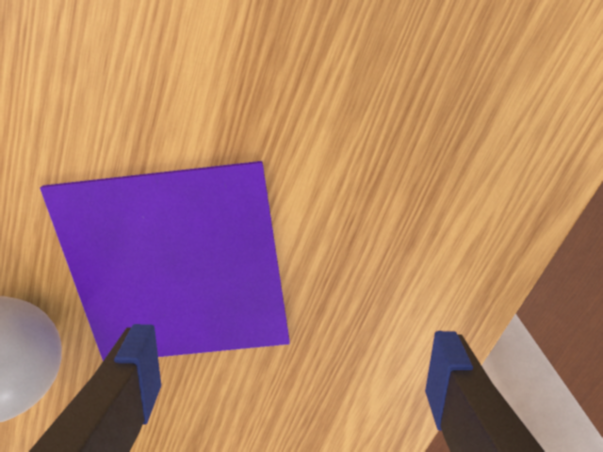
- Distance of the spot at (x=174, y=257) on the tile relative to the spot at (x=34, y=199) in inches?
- Around 2.7in.
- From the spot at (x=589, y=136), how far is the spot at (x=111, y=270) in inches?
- Around 8.9in.
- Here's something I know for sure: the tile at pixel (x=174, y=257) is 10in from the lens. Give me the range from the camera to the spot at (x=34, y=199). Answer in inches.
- Around 9.6in.
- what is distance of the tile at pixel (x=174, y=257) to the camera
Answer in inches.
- 10in.
